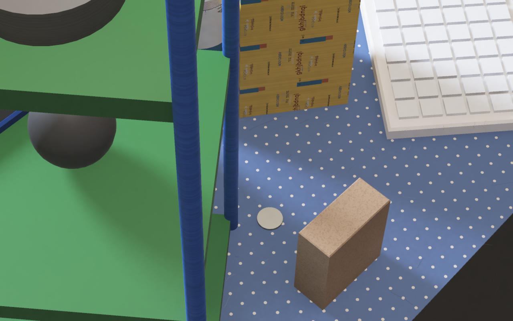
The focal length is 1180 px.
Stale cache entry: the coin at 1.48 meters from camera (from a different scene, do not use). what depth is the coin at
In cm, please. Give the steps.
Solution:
Physical size ≈ 1.9 cm
Opposite edges: (257, 218), (282, 218)
Apparent size = 282 - 257 = 25 px
Depth = focal length · physical size / apparent size = 1180 · 1.9 / 25 = 89.7 cm
